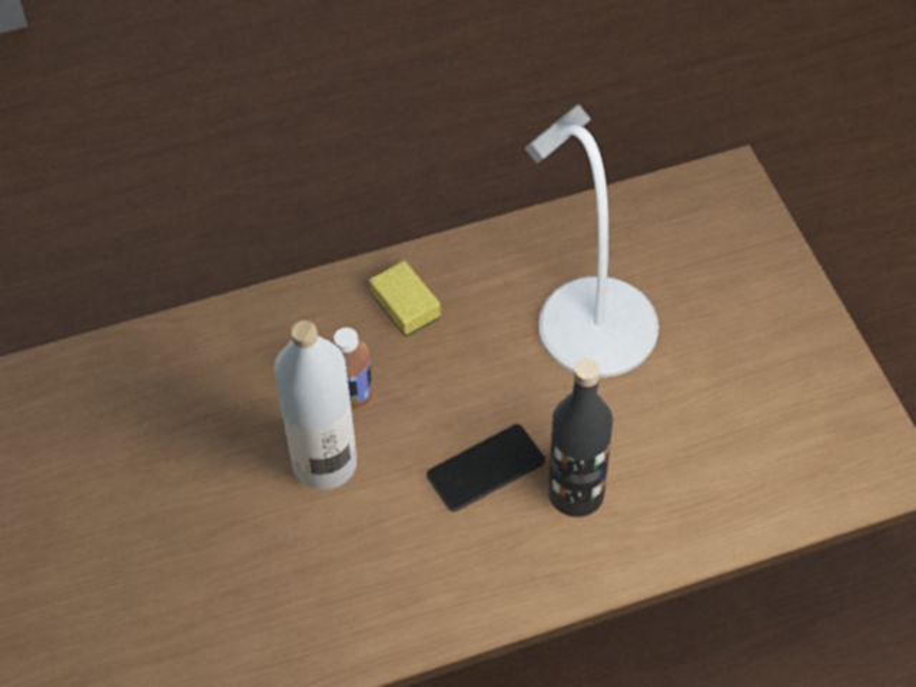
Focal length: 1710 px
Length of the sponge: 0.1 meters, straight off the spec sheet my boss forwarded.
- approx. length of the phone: 0.15 meters
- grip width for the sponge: 0.07 meters
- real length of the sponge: 0.1 meters
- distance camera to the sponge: 2.41 meters
